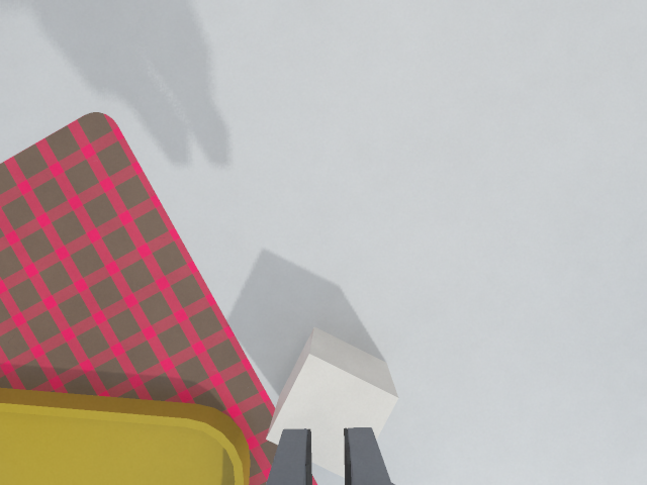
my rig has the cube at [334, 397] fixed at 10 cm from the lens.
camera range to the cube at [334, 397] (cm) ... 10
